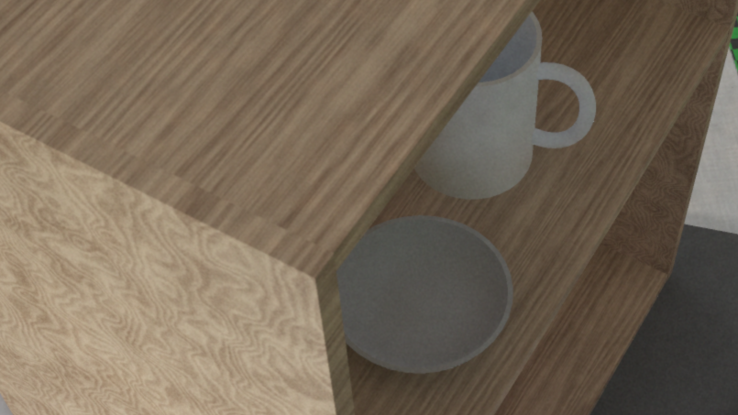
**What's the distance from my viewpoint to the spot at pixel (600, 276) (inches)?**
45.4 inches

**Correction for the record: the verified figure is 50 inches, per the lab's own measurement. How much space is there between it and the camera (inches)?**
50 inches

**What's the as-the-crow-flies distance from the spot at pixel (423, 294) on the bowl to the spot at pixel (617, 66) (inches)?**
9.9 inches

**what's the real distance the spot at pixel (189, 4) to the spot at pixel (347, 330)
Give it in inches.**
13.1 inches

